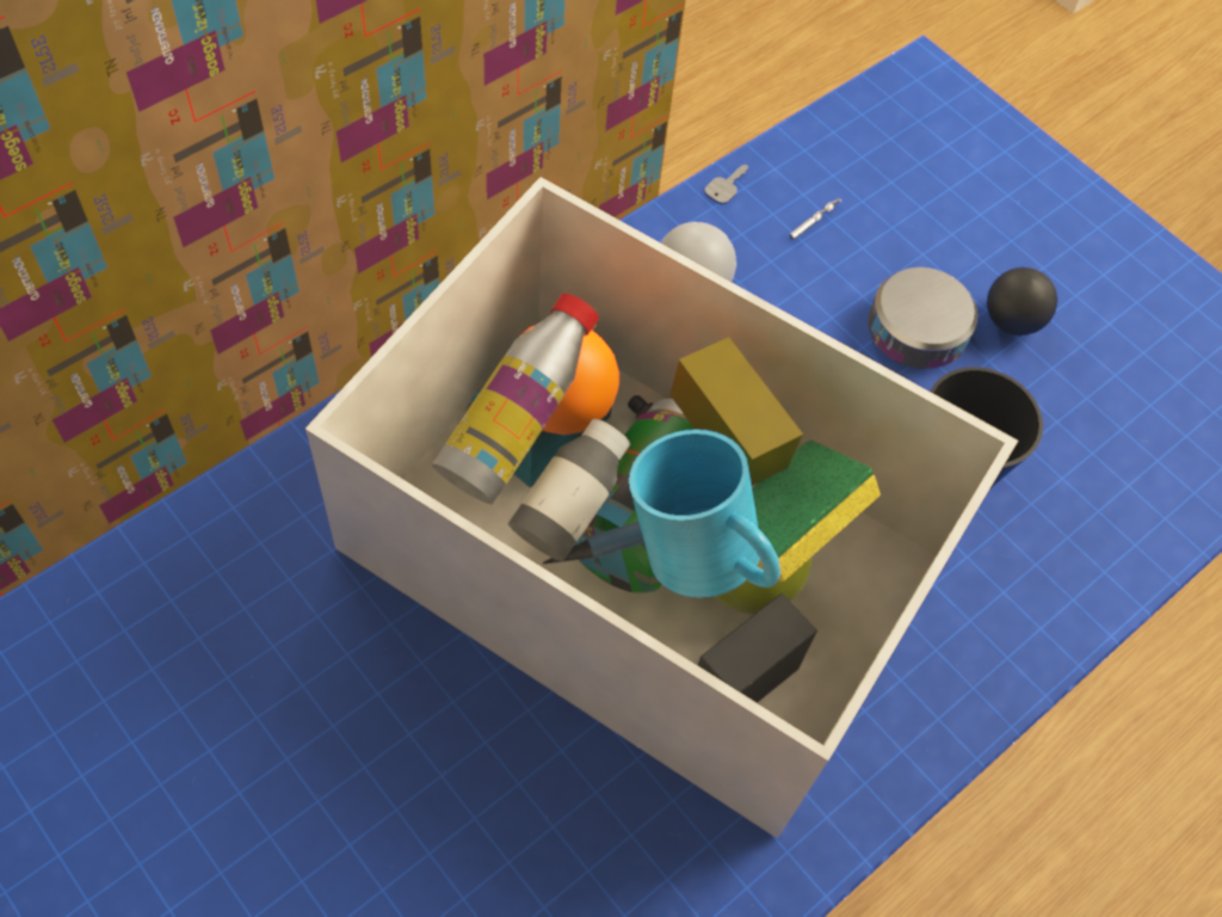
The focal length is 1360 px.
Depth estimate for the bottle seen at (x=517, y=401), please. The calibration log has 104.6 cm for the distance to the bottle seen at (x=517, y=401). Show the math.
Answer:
Depth ≈ 104.6 cm (as stated)
So the depth is 104.6 cm.
